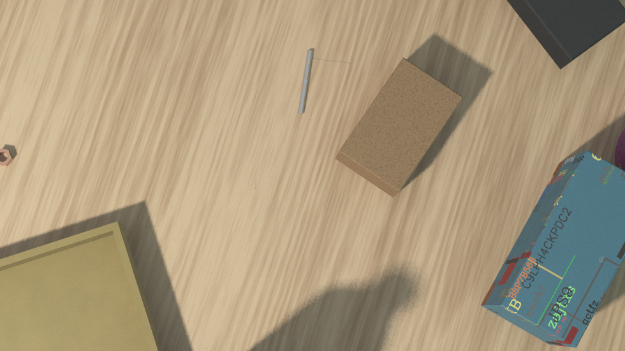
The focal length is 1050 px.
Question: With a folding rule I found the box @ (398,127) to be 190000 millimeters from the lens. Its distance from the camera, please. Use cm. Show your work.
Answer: 190000 millimeters can't be right, so I'll go by the picture.
Physical span ≈ 5.6 cm
Edge pixels: (369, 107), (428, 147)
Span in pixels = √((428 − 369)² + (147 − 107)²) = 71 px
Distance from the camera = focal length × physical span ÷ span in pixels = 1050 × 5.6 ÷ 71 = 82.8 cm
